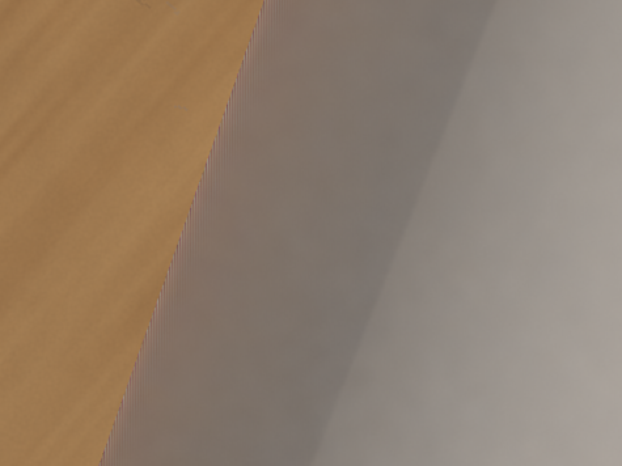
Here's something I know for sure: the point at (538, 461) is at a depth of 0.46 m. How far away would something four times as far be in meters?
1.84 m.

